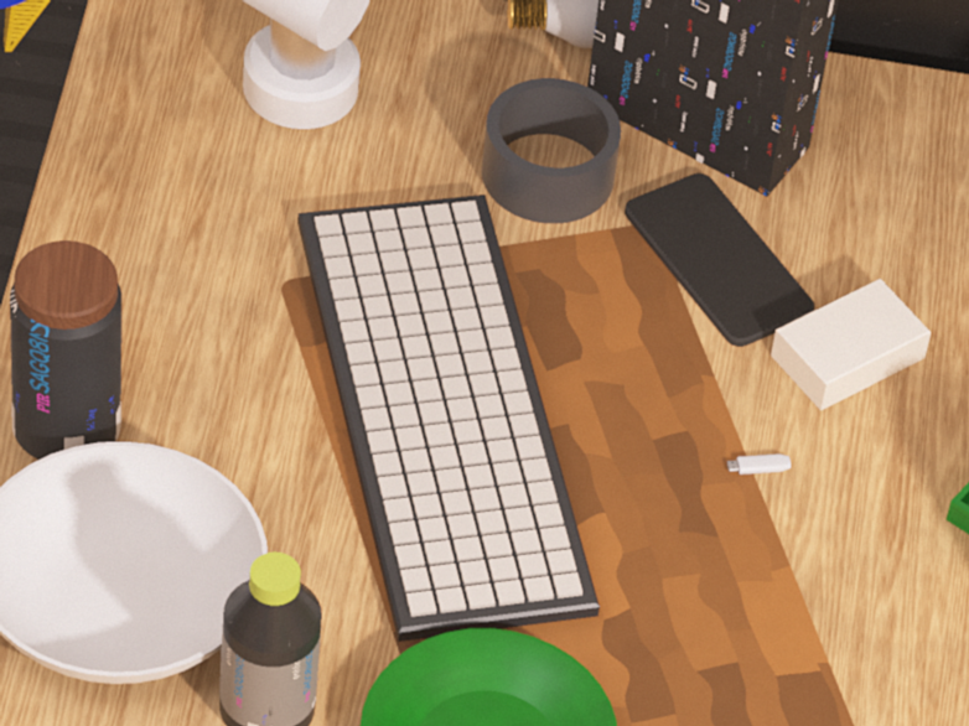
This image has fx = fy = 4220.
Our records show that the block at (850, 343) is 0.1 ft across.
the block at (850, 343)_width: 0.1 ft.
